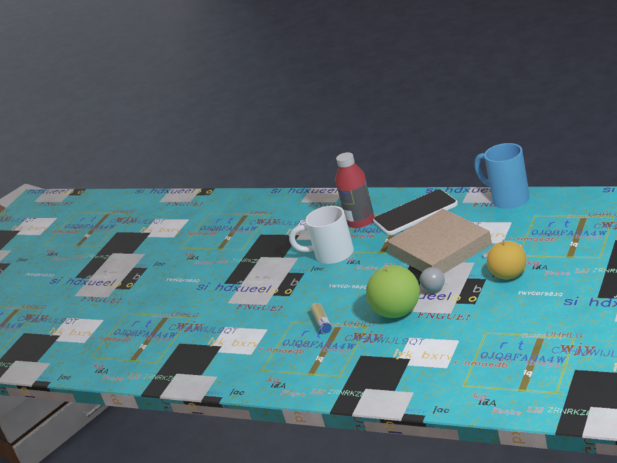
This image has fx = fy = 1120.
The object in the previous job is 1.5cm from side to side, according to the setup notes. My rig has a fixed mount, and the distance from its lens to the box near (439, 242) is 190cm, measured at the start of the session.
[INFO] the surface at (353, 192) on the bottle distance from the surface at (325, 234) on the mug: 12cm
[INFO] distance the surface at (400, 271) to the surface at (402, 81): 314cm
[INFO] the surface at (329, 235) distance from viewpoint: 195cm
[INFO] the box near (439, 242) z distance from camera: 190cm
